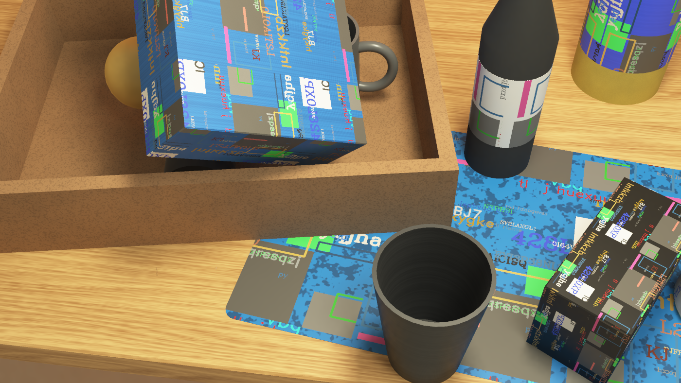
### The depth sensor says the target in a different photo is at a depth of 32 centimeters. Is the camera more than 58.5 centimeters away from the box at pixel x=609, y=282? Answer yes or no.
No

